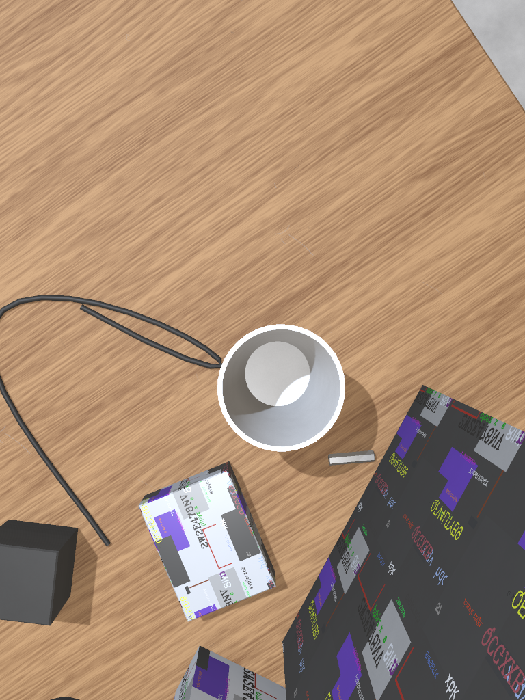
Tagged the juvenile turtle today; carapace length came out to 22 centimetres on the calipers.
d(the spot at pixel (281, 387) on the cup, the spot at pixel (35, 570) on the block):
21 centimetres
